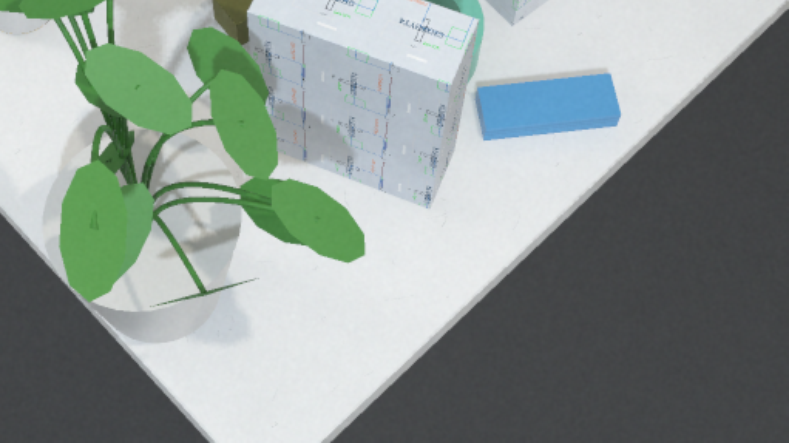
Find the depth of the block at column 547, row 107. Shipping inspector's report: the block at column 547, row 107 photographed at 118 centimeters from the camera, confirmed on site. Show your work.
Distance ≈ 118.0 cm, as given
So the depth is 118.0 cm.
